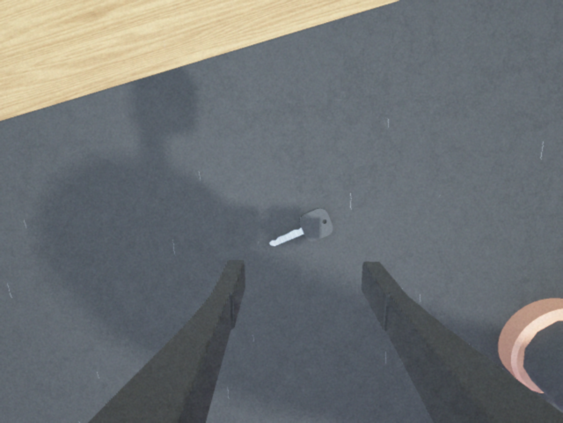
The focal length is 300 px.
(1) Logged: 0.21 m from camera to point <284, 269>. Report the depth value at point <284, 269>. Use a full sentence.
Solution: Measured from the camera, point <284, 269> is 0.21 m away.
